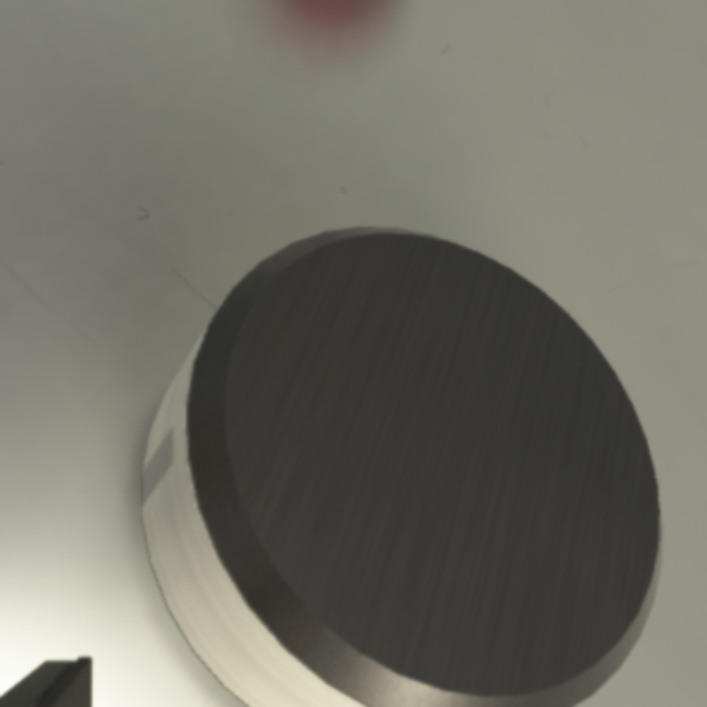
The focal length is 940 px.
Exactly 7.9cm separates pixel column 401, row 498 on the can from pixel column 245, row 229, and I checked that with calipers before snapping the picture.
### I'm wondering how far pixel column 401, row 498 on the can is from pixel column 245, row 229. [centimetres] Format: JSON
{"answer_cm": 7.9}

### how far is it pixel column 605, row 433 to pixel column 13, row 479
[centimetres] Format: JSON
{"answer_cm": 9.7}

